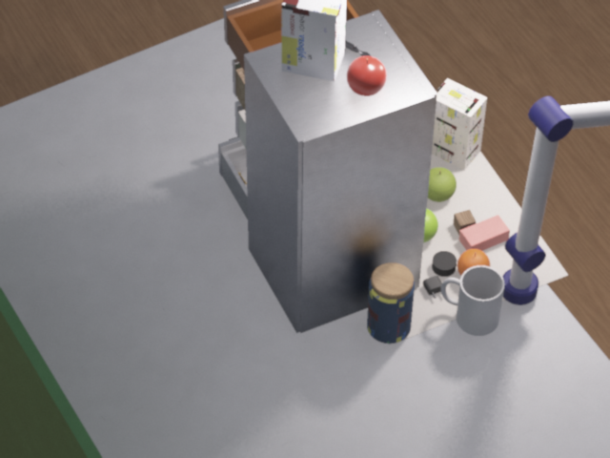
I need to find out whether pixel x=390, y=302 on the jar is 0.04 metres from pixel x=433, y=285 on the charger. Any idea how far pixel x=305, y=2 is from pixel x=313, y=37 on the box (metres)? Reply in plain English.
They're about 0.07 metres apart.

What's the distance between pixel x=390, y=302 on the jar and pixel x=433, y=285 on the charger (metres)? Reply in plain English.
Roughly 0.19 metres in a straight line.

